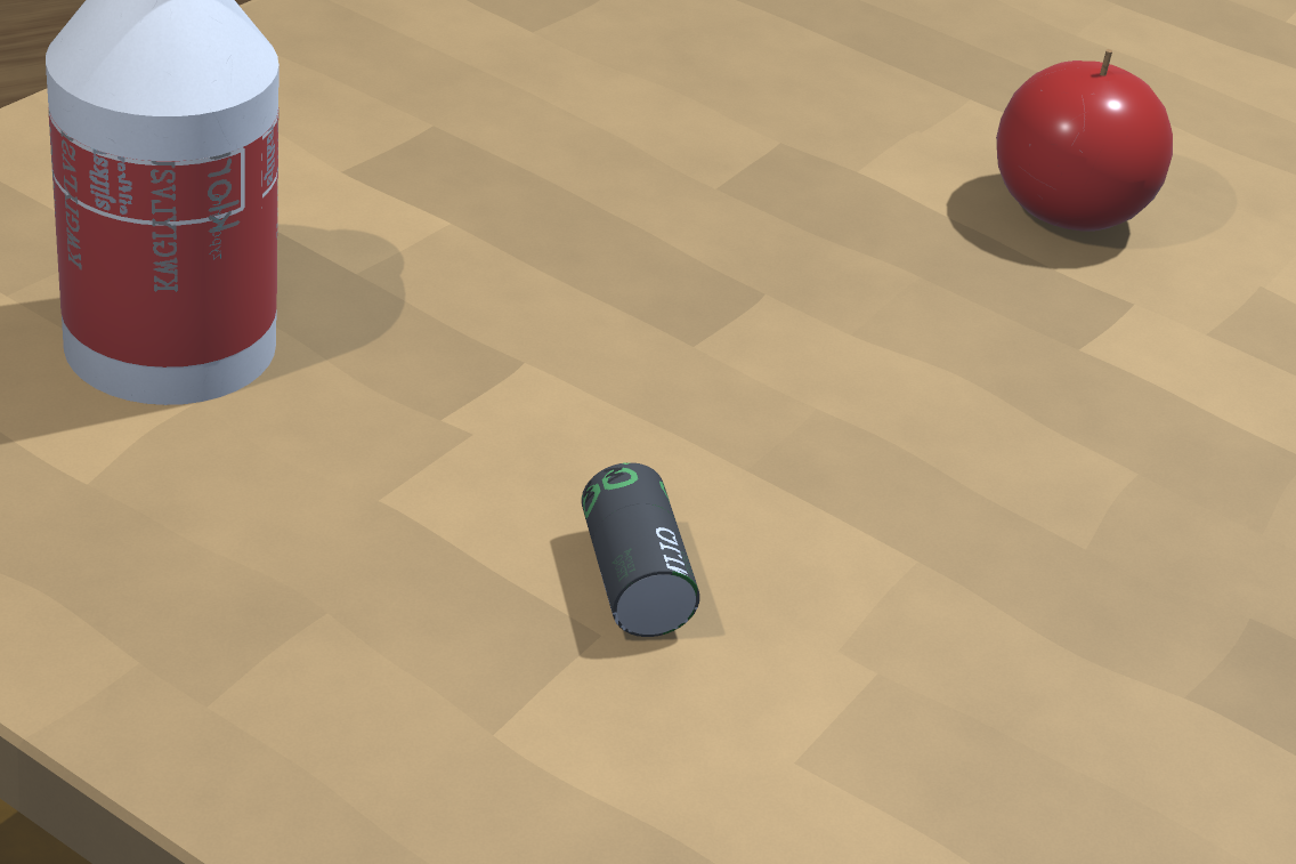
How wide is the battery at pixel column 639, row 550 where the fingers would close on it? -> 25 mm
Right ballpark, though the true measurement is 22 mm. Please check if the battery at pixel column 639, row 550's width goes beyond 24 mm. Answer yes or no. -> no
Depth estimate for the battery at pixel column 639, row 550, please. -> 542 mm
